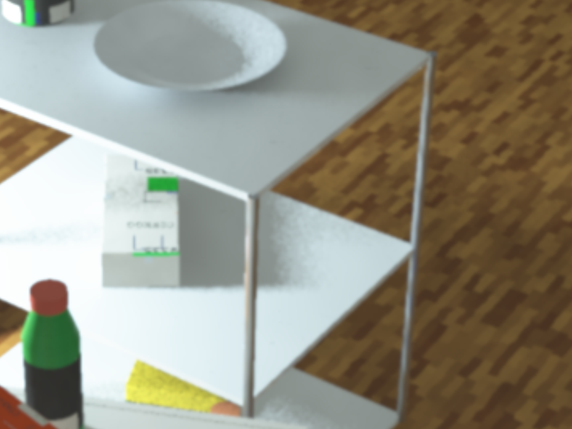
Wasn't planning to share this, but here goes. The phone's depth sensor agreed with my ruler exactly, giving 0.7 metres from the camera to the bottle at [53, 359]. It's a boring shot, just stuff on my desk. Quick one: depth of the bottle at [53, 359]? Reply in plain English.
Relative to the camera, the bottle at [53, 359] sits at a depth of 0.7 metres.
